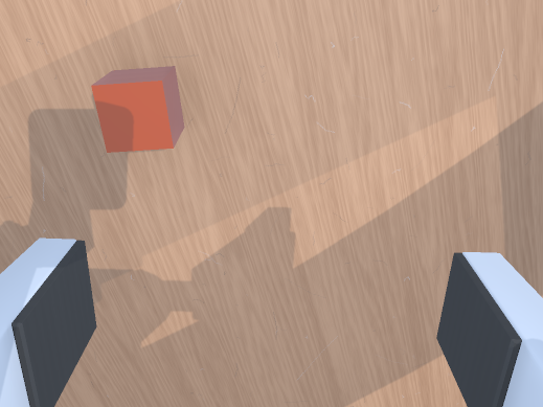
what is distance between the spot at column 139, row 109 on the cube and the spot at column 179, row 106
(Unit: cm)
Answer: 2.6 cm
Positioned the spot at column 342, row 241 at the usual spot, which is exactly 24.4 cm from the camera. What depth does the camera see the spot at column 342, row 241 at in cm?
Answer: 24.4 cm
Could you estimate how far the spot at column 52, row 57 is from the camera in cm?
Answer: 20.4 cm
